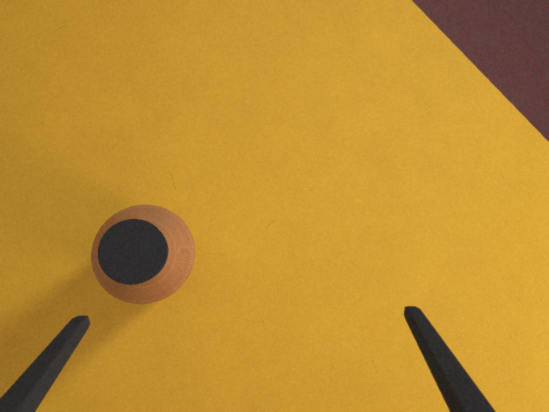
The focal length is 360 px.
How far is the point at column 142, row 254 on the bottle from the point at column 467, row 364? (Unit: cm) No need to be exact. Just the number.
36

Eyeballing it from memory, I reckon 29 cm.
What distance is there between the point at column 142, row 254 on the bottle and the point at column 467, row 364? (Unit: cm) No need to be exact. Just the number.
36

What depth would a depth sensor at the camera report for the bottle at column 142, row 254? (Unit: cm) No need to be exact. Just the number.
17

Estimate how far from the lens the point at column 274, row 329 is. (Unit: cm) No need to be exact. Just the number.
33

